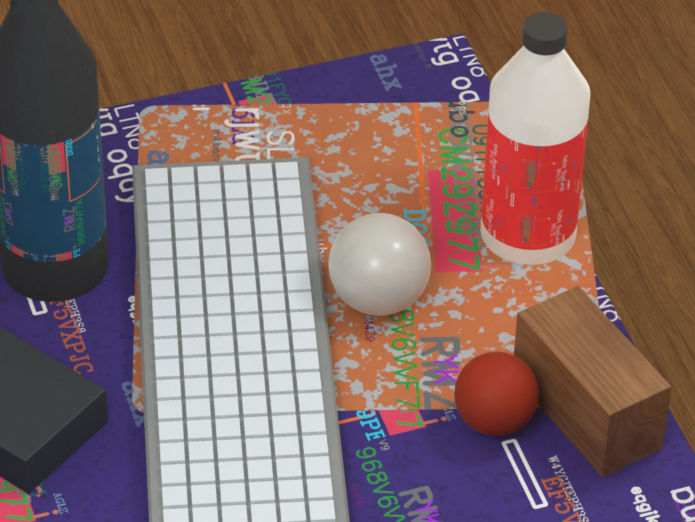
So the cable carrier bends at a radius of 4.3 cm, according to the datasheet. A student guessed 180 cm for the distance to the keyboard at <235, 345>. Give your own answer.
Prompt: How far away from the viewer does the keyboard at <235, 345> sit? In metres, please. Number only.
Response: 1.99

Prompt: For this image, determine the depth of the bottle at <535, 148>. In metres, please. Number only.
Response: 1.99

